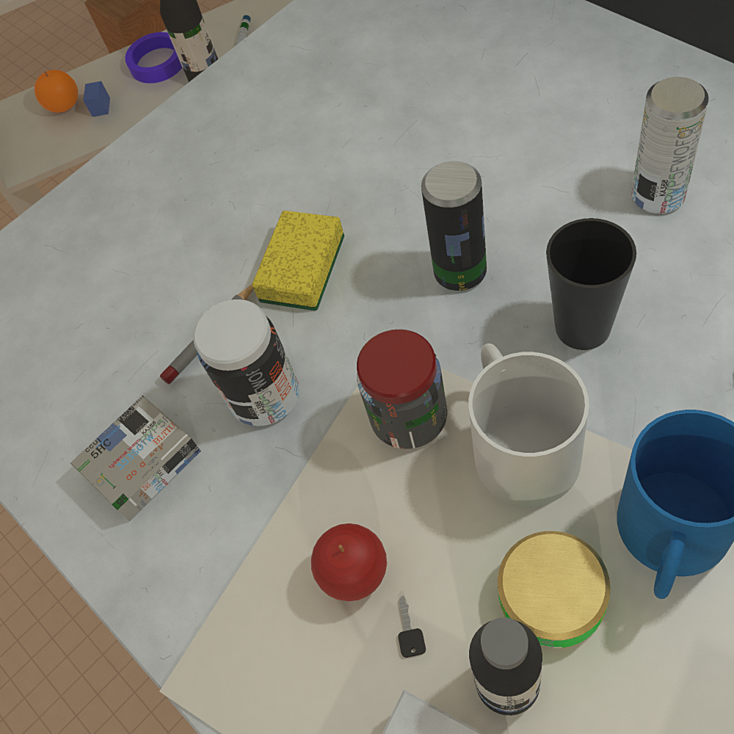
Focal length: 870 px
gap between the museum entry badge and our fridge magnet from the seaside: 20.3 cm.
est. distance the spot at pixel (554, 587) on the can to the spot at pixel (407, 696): 13.8 cm
